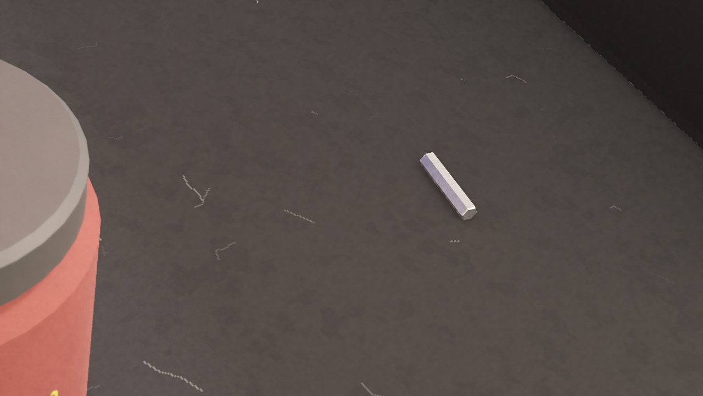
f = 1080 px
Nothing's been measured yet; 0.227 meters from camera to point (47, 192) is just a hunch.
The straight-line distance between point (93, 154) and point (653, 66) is 0.248 meters.
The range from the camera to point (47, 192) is 0.219 meters.
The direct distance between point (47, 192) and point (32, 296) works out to 0.021 meters.
